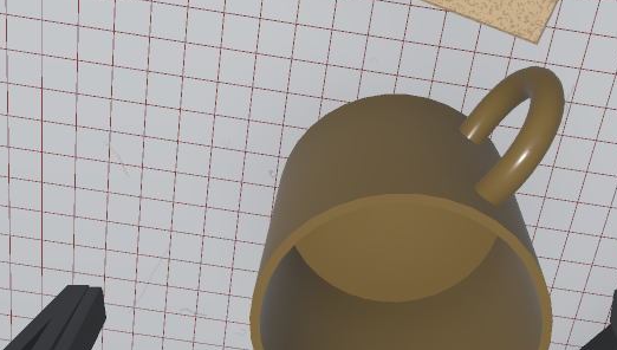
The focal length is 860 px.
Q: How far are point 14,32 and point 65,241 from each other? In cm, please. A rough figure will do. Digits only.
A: 9
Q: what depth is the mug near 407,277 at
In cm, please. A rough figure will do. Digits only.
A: 34
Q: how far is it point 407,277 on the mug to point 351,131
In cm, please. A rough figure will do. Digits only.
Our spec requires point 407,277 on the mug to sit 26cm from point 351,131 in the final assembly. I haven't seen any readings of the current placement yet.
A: 8
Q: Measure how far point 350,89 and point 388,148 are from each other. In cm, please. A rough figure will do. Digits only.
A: 6
